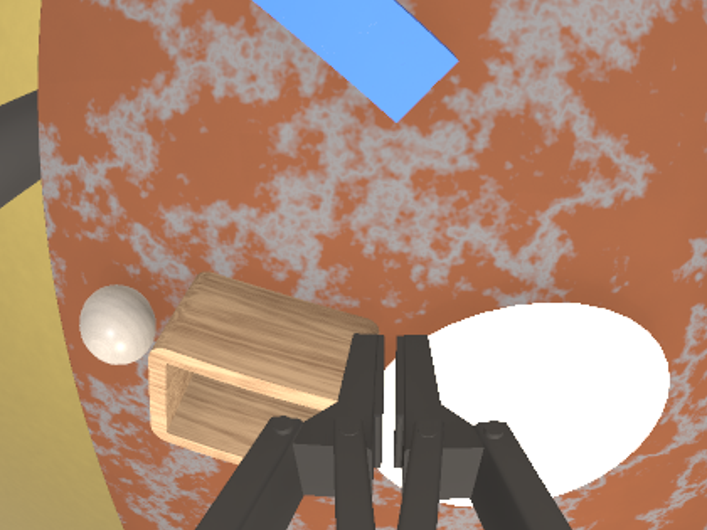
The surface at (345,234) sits 20.9 cm from the camera.
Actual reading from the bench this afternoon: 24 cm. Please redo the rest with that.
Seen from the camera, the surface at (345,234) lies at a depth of 24 cm.
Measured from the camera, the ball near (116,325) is 24 cm away.
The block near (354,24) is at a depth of 16.7 cm.
